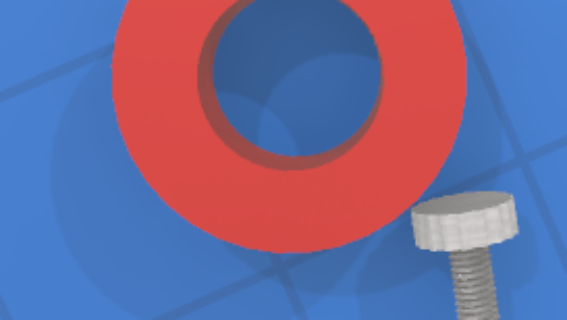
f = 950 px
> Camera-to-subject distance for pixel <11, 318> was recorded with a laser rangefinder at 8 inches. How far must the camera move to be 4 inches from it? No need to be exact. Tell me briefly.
That would be 4 inches.
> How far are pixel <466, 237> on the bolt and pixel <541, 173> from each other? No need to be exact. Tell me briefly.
It comes to 1 inch.
